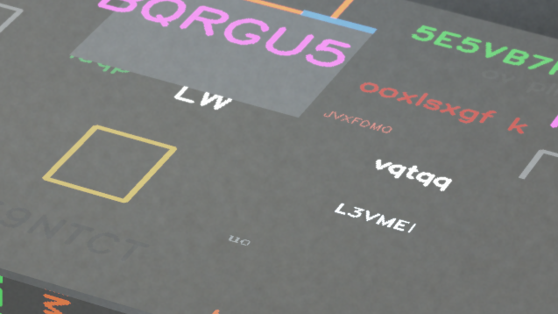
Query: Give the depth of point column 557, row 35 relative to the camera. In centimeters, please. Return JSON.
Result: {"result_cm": 74.9}
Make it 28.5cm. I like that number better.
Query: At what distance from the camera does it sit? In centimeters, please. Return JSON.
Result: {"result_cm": 74.9}
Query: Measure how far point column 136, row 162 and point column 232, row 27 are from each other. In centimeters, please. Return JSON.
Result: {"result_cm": 4.7}
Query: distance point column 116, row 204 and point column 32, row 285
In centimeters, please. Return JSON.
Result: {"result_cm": 2.5}
